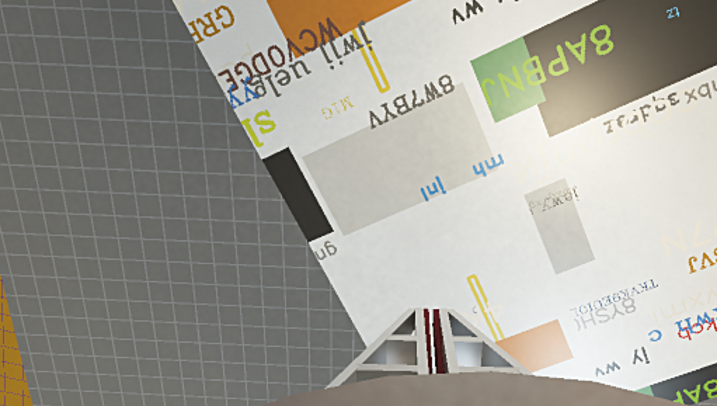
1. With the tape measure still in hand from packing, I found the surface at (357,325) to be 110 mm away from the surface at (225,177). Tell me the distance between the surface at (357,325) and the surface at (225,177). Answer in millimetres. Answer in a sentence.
You said it's 110 mm.
